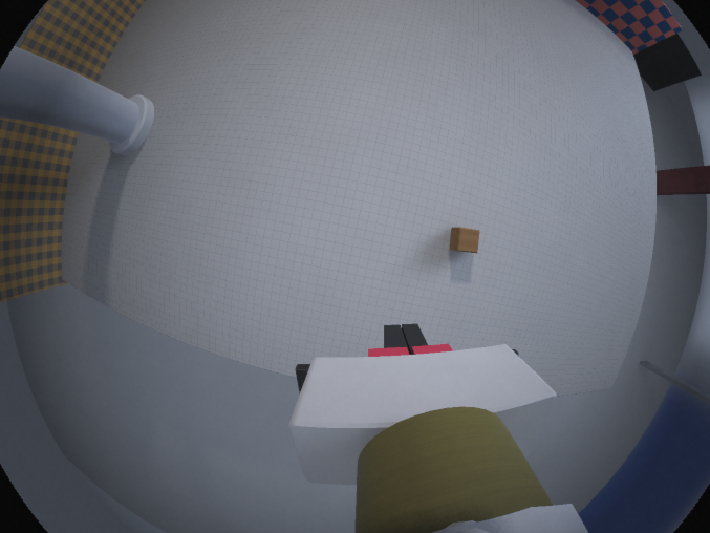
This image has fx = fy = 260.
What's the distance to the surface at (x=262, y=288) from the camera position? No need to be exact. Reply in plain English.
0.27 m or so.
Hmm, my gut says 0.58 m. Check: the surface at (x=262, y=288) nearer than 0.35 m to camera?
yes
